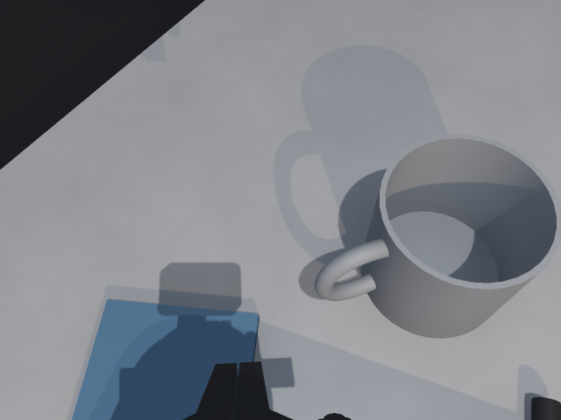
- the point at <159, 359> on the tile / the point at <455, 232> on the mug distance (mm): 201
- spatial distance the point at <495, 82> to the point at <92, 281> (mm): 335
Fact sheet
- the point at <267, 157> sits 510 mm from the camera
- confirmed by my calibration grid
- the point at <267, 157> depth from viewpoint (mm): 510
